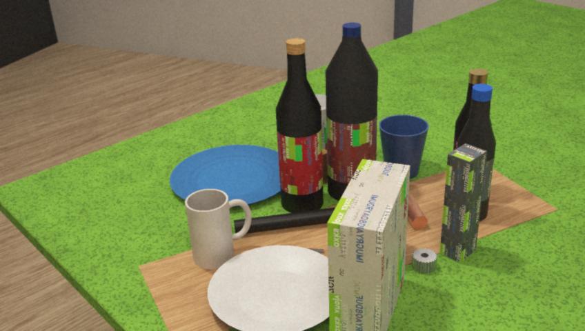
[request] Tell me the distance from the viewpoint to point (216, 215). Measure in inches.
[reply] 39 inches.
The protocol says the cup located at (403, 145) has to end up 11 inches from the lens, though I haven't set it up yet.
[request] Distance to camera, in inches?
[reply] 47 inches.
